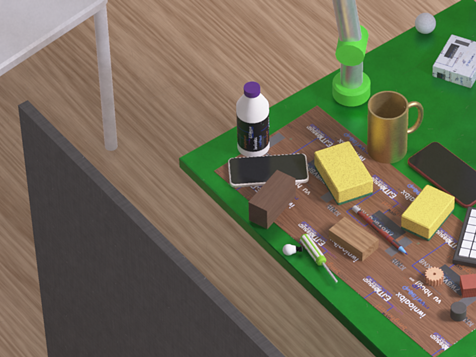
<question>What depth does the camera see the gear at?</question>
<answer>Around 4.62 m</answer>
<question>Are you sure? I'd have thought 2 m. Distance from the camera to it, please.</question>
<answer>Around 4.62 m</answer>
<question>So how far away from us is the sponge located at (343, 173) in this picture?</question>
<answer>Around 4.76 m</answer>
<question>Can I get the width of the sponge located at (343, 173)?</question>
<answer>Around 0.08 m</answer>
